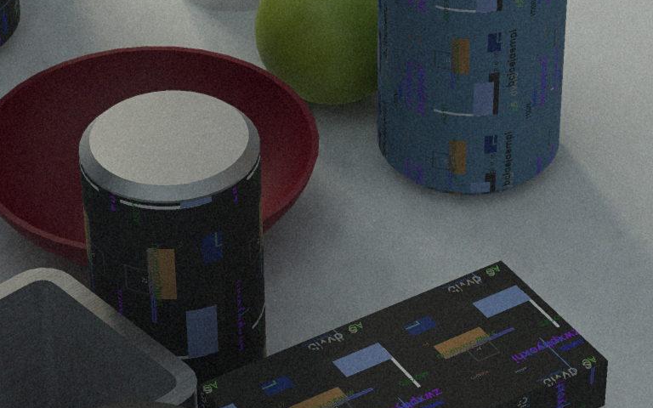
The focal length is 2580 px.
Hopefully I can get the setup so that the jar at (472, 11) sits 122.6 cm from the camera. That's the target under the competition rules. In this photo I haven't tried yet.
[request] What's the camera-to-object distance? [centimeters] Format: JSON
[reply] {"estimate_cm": 104.3}
